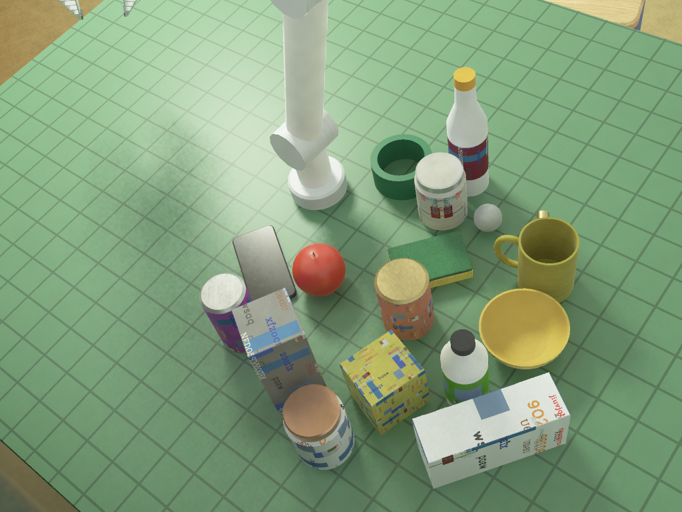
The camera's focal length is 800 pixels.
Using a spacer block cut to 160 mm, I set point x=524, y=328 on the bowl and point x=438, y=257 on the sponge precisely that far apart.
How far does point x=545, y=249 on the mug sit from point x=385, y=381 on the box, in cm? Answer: 32.2
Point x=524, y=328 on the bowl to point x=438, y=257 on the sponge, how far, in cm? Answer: 16
